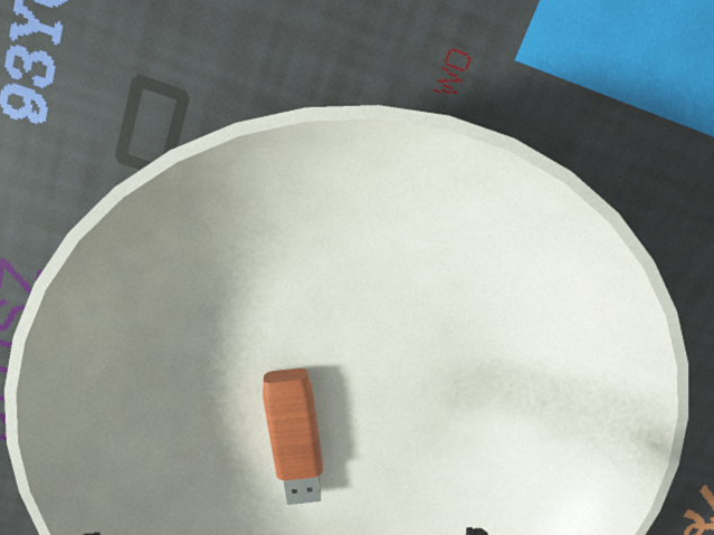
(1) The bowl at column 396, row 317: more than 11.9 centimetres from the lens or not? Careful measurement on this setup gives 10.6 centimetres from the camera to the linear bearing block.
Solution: Yes
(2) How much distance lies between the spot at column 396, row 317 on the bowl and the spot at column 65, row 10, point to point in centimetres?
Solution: 13.1
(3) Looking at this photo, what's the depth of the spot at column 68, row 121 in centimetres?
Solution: 16.3
